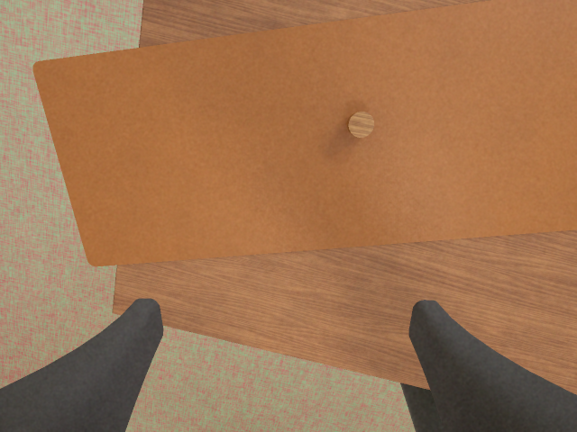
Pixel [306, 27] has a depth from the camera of 35.3cm.
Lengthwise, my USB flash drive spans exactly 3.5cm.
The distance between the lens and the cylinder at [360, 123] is 35.1cm.
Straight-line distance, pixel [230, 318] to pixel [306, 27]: 34cm.
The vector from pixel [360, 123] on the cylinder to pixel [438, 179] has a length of 11cm.
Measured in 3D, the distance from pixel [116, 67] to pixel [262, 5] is 16.2cm.
